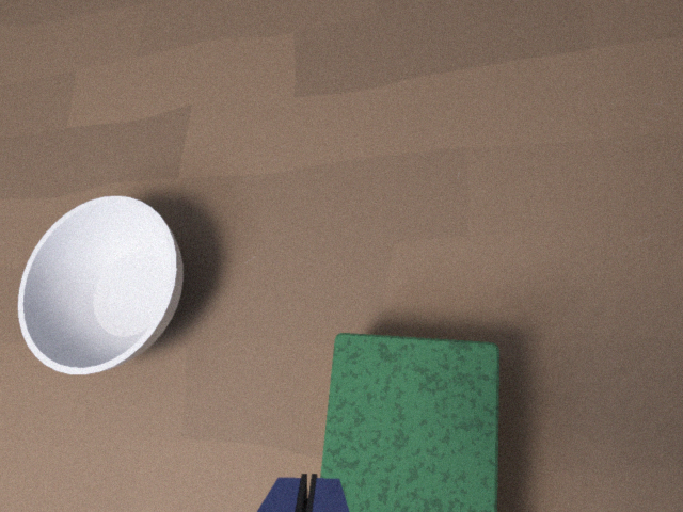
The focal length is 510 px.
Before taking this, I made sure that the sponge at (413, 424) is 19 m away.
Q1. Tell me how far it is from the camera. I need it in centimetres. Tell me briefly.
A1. About 19 cm, going by the photo. Is 19 m a typo?

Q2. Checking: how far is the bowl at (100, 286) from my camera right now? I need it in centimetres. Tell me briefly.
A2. Roughly 28 cm.

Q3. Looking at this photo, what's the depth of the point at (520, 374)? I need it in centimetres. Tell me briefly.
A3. Estimated at 22 cm.

